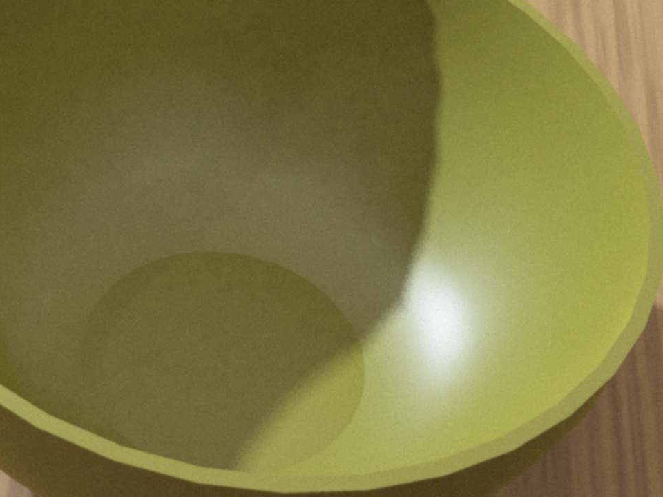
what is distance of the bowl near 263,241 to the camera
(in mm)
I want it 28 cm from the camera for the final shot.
381
